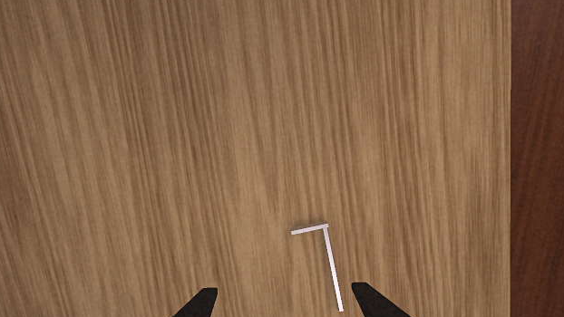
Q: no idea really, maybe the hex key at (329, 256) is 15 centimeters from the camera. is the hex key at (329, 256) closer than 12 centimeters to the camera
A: No
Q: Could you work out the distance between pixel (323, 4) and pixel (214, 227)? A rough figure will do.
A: Approx. 15 centimeters
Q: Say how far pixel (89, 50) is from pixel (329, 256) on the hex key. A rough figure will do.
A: Approx. 19 centimeters
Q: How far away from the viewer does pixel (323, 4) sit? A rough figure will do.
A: Approx. 17 centimeters
